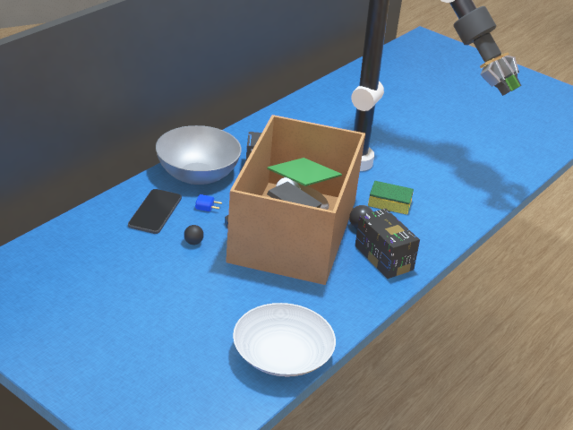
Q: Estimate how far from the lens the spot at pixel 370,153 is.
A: approximately 2.17 m
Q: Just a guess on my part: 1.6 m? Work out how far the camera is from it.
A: approximately 2.17 m
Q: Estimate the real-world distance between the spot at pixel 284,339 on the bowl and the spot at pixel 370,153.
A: approximately 0.62 m
